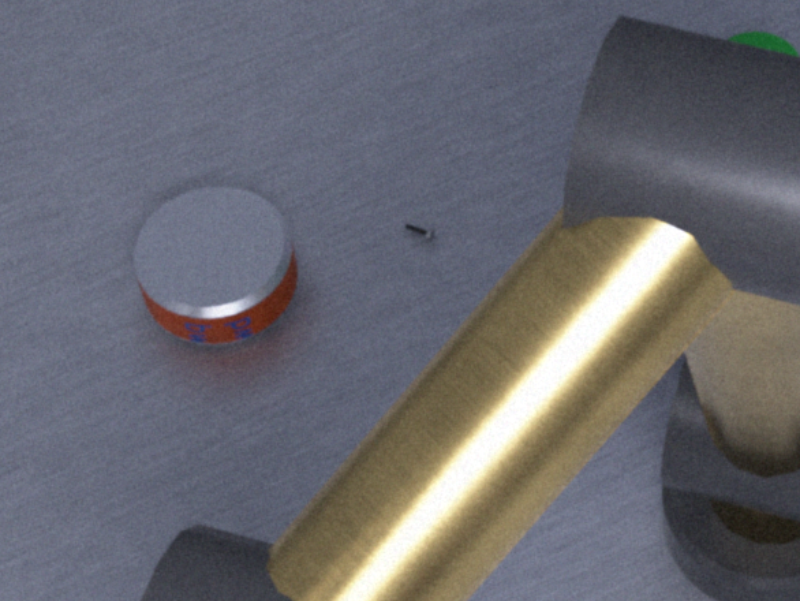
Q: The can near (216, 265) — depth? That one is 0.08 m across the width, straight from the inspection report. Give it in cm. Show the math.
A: Real span = 8.0 cm (your figure)
Opposite edges: (140, 284), (292, 246)
Apparent span = √((292 − 140)² + (284 − 246)²) = 157 px
Focal length ≈ 2700 px
Depth = focal length × real span / apparent span = 2700 × 8.0 / 157 = 137.6 cm
